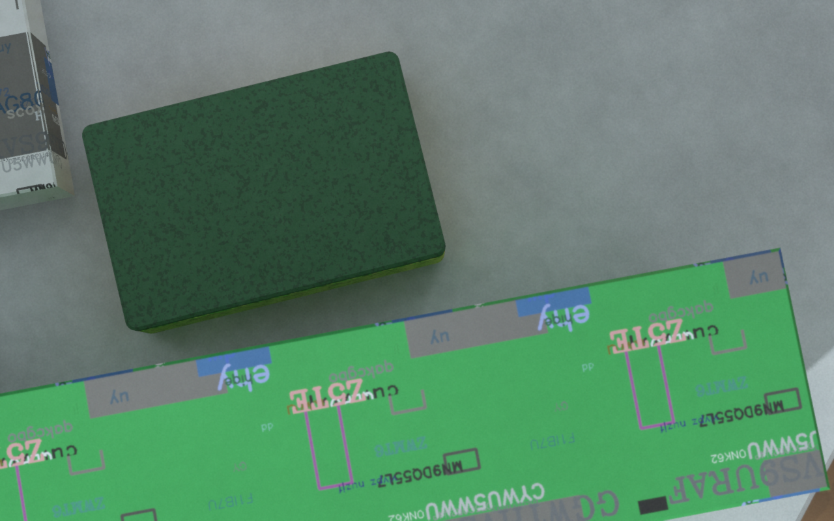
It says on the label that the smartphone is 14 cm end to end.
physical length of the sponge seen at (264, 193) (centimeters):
10
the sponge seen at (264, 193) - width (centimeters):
7
